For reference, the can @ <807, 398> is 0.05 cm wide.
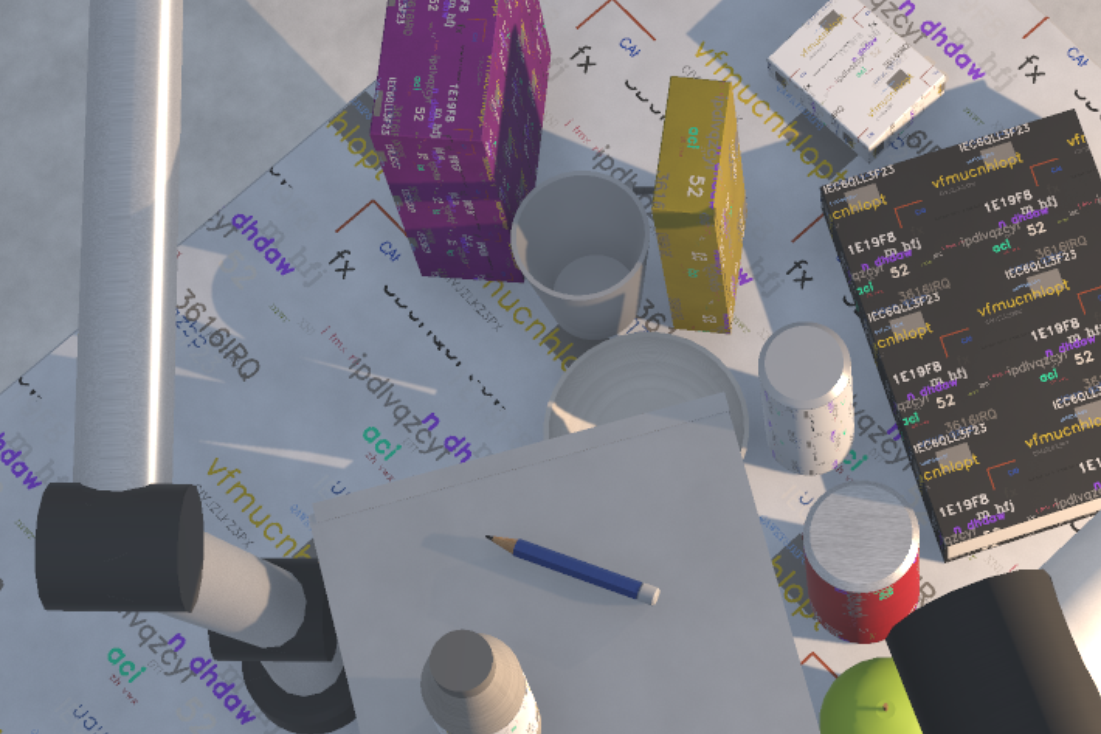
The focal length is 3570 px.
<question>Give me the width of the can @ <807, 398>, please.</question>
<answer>About 0.05 meters, going by the photo. Is 0.05 cm a typo?</answer>
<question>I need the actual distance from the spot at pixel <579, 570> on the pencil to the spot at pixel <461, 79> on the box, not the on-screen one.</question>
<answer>roughly 0.32 meters</answer>
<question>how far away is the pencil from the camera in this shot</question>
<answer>roughly 1.82 meters</answer>
